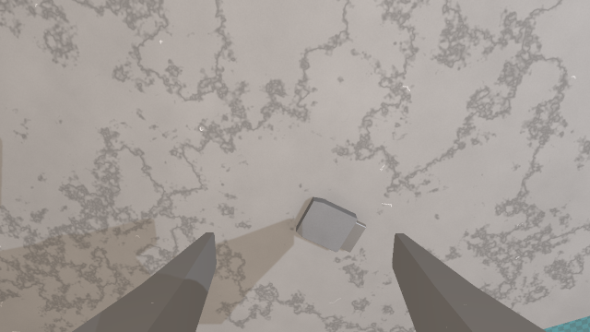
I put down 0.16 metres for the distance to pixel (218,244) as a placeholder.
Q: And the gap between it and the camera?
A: 0.235 metres
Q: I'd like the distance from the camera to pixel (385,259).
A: 0.239 metres
